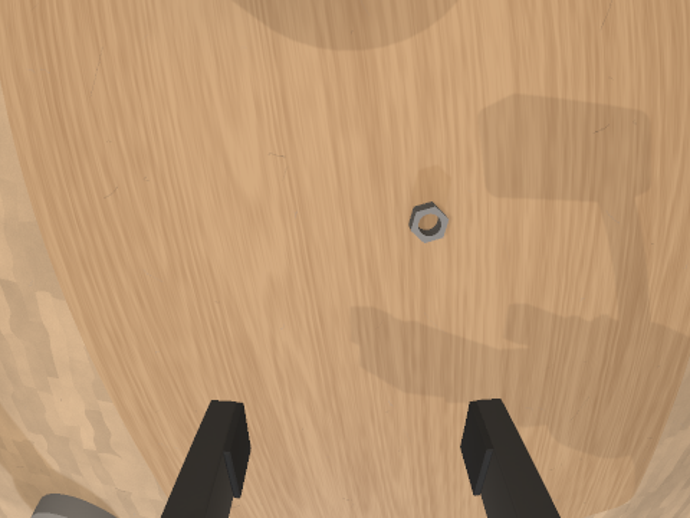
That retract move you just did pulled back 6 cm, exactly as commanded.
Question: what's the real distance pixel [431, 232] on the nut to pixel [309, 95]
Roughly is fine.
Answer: 7 cm

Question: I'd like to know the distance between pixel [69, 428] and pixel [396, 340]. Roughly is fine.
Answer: 20 cm

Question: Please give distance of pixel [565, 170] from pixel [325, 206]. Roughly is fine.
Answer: 10 cm

